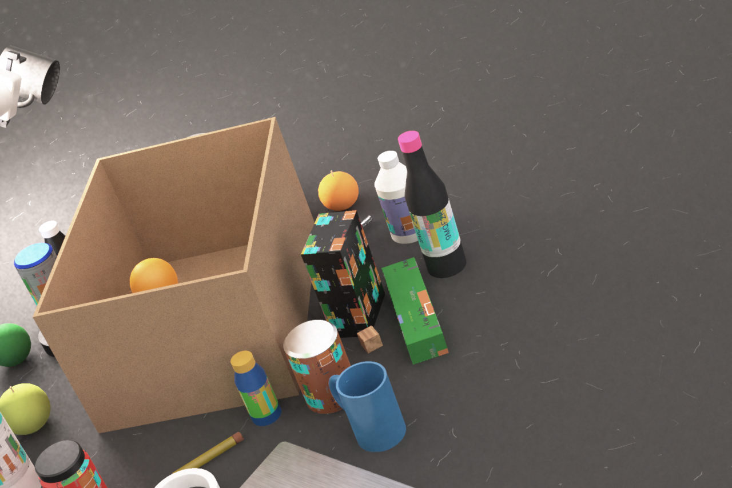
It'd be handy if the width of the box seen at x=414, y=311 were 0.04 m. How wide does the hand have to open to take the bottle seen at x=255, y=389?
0.04 m.
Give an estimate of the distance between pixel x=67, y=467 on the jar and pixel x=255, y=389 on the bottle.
0.26 m.
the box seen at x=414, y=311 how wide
0.05 m.
